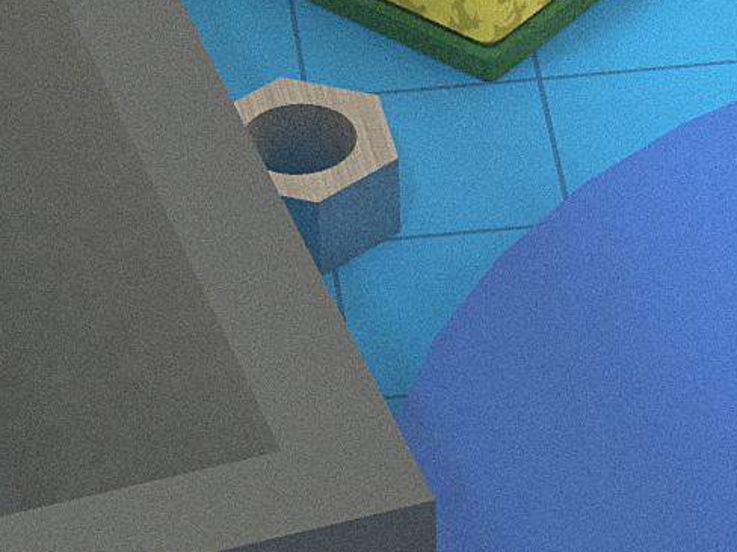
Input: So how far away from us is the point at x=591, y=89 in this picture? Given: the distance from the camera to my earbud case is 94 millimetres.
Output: 780 millimetres
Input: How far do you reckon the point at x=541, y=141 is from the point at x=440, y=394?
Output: 77 millimetres
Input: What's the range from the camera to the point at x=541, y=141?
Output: 771 millimetres
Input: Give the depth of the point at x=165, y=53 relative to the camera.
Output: 589 millimetres
